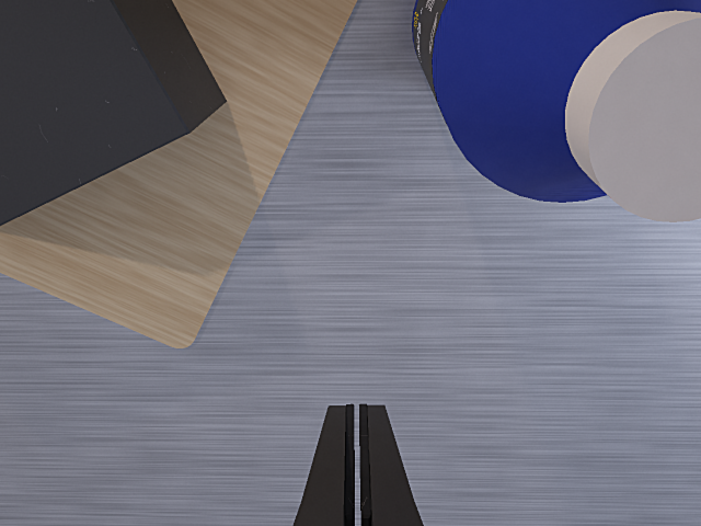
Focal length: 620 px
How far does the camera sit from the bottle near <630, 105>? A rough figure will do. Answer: 9 cm.
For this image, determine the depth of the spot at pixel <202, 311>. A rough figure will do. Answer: 33 cm.
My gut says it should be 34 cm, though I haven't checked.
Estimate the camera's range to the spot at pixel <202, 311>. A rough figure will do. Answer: 33 cm.
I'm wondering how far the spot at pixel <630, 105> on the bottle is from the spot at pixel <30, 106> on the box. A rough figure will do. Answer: 21 cm.
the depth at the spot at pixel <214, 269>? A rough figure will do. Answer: 31 cm.
